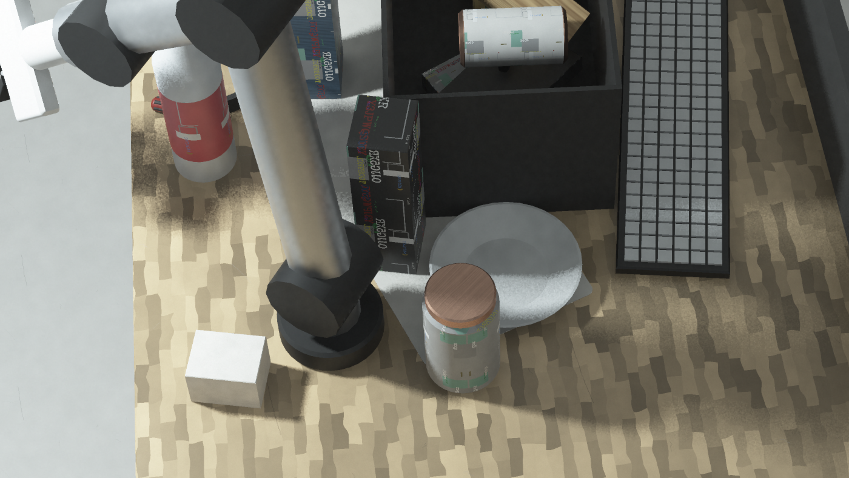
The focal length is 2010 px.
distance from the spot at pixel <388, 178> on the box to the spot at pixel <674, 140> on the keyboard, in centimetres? Roughly 41 centimetres.
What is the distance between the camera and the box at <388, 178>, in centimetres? Roughly 218 centimetres.
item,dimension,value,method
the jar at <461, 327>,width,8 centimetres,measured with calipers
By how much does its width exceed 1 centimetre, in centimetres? 7 centimetres.
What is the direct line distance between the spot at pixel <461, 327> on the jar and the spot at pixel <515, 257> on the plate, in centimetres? Roughly 23 centimetres.
